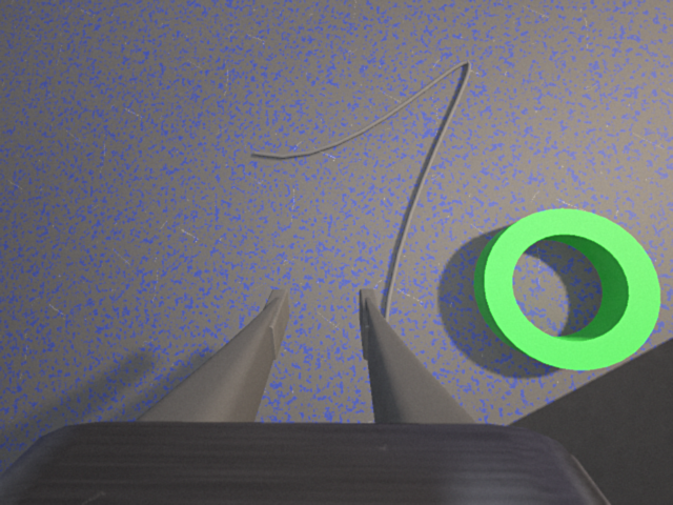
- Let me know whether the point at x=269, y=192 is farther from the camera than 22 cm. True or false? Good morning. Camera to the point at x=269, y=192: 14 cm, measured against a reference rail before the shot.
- false
